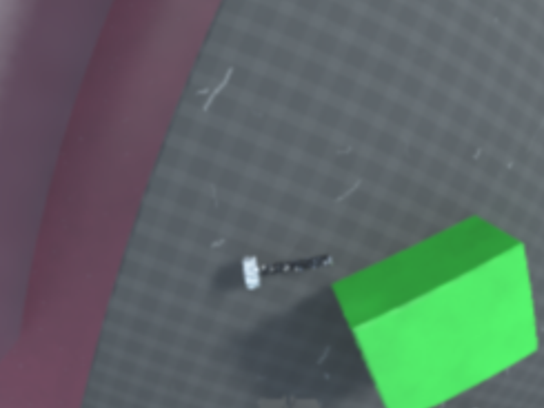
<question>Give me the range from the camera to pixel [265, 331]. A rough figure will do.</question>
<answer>It's 21 cm away.</answer>
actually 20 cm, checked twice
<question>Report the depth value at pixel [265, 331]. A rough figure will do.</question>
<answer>The stated value is 20 cm.</answer>
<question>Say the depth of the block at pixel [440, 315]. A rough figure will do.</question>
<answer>That's 16 cm.</answer>
